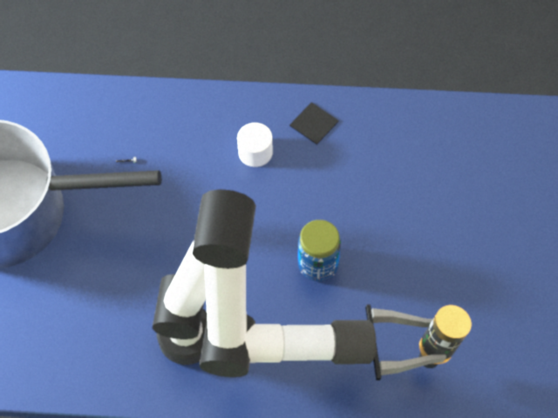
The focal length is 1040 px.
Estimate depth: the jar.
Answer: about 1.5m
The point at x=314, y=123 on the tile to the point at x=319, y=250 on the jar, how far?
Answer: about 0.29m
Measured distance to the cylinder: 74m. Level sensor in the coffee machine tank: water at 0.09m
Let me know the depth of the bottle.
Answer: about 1.36m
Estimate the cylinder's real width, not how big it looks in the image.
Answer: about 0.05m
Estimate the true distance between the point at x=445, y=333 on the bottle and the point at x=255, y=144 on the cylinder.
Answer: about 0.46m
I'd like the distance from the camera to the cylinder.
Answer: Roughly 1.64m. The 74m figure must have the wrong number or unit.
